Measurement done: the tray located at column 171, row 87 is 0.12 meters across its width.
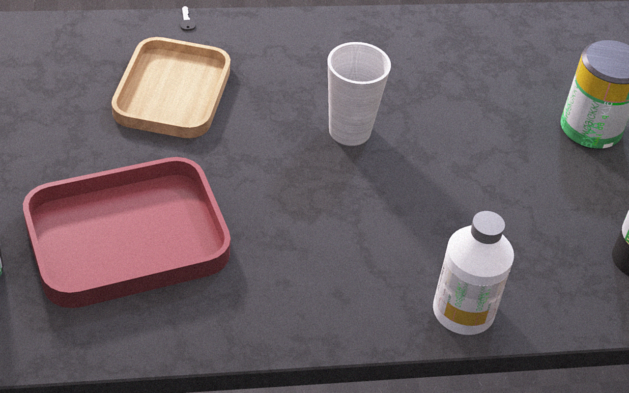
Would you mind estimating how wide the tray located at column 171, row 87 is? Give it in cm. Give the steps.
Physical span = 12.0 cm (as stated)
Answer: 12.0 cm
